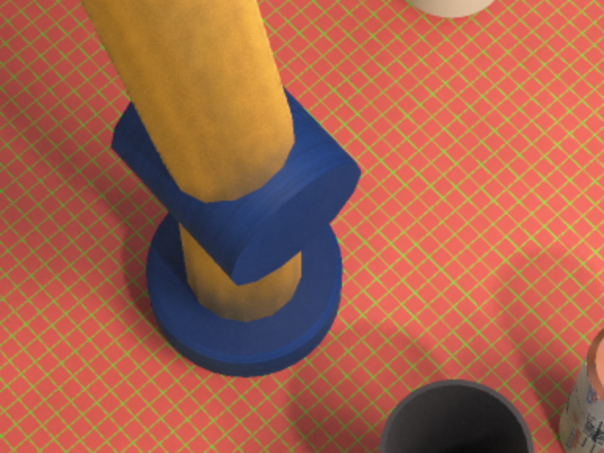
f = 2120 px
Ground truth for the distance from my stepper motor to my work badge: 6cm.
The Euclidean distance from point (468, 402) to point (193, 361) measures 17.8cm.
